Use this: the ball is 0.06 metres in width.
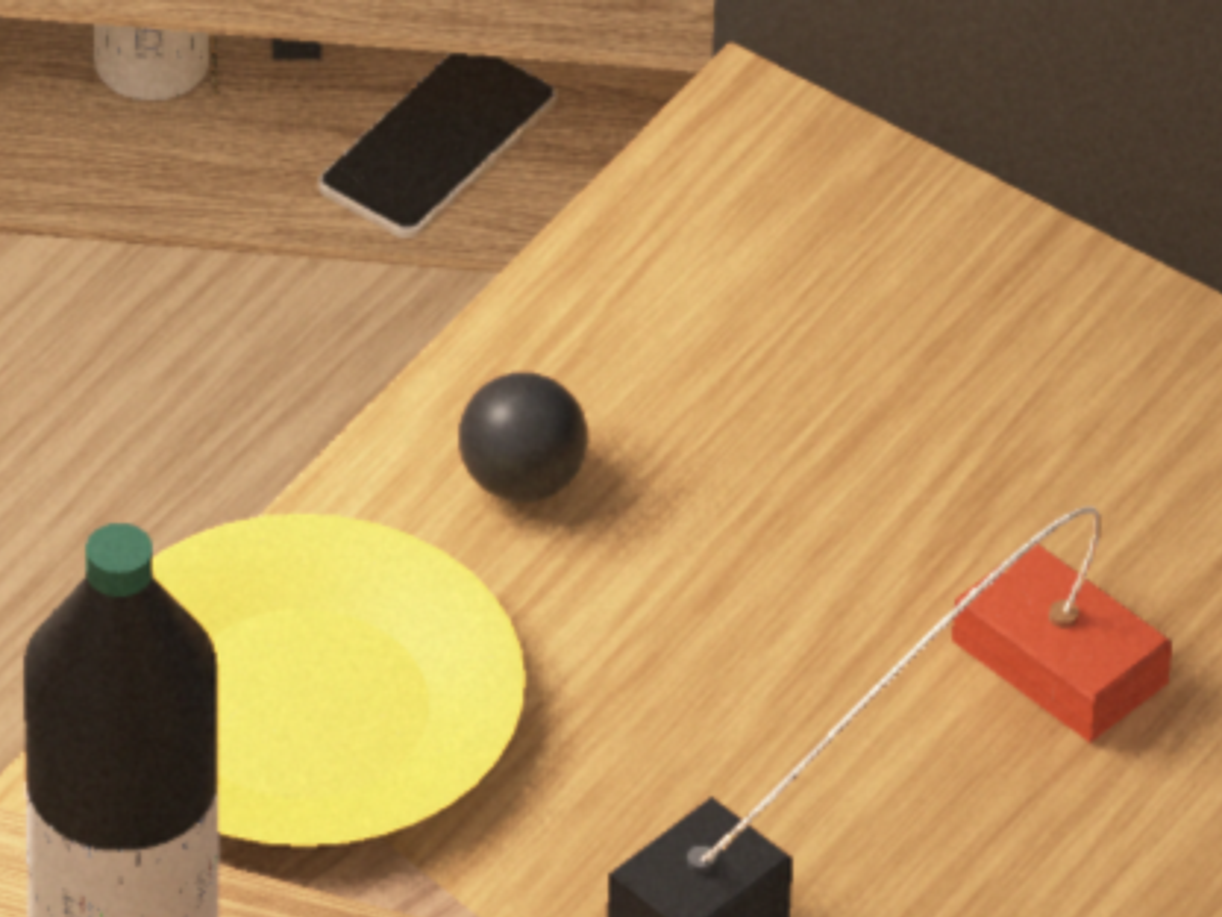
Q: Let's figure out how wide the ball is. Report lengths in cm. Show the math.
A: Actual span = 6.0 cm (from the question)
Answer: 6.0 cm
